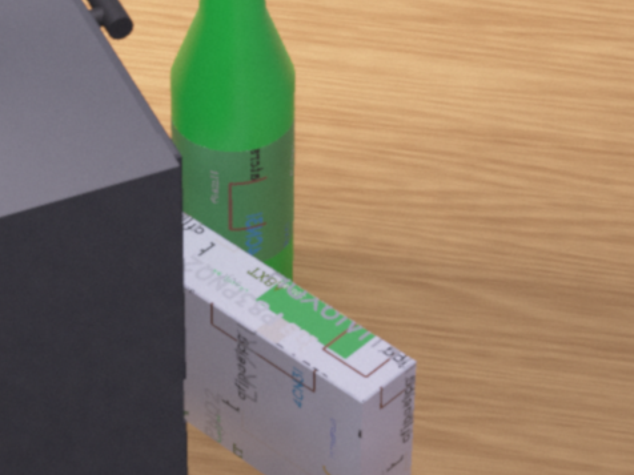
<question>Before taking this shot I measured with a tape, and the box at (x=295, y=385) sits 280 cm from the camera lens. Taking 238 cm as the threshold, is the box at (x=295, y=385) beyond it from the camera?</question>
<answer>yes</answer>
